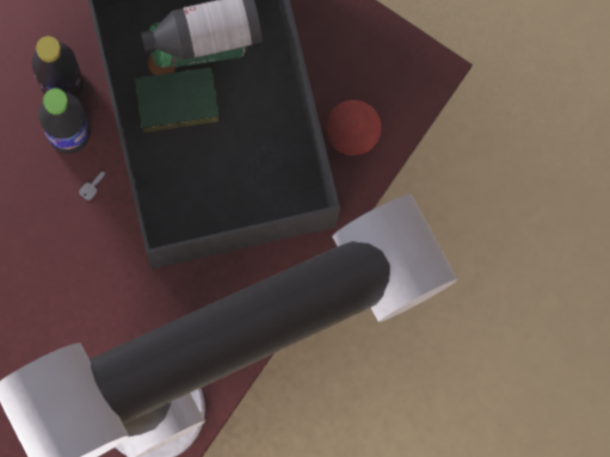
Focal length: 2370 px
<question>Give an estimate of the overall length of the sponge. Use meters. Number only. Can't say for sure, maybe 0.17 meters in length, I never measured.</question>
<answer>0.1</answer>
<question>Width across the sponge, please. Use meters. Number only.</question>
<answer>0.07</answer>
